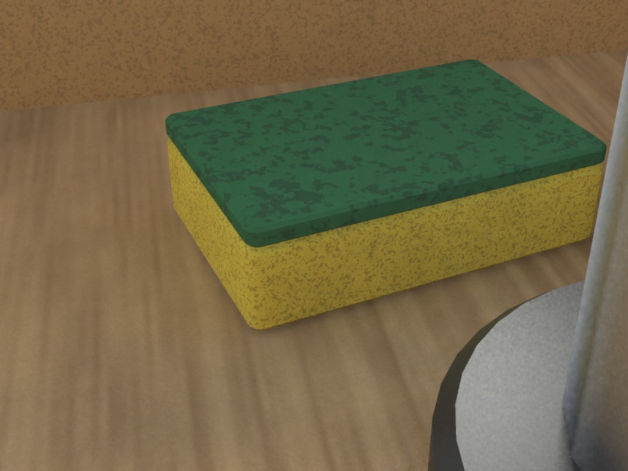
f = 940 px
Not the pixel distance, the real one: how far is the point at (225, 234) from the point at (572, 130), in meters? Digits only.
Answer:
0.107
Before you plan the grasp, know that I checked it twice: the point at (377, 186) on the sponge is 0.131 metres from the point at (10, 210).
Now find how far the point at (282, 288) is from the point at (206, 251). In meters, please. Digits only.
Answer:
0.04
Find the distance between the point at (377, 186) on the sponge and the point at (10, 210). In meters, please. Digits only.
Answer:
0.131
